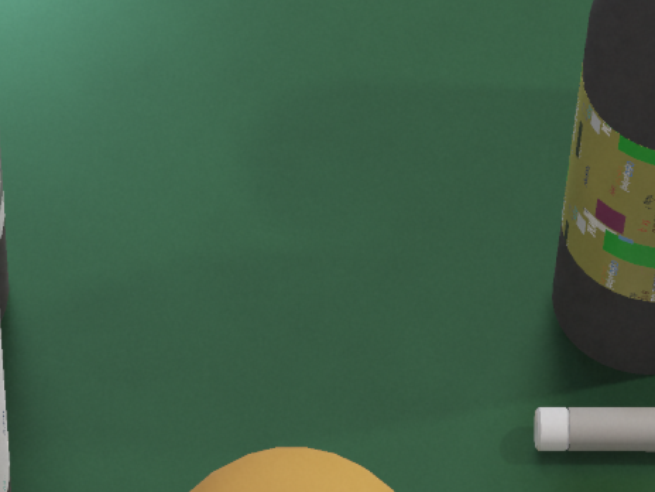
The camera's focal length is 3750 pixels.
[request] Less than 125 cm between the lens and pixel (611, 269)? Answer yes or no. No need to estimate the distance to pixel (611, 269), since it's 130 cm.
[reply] no
